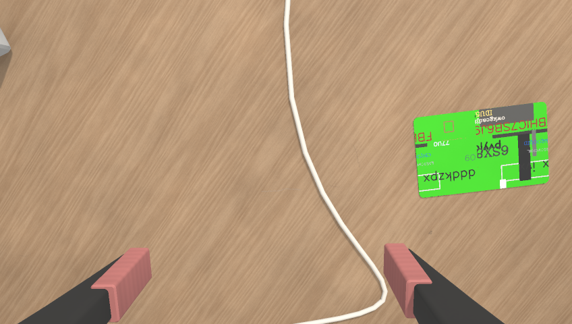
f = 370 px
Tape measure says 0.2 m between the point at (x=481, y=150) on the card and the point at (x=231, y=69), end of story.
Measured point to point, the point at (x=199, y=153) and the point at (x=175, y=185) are 0.03 m apart.
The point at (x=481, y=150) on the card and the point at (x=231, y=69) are 0.2 m apart.
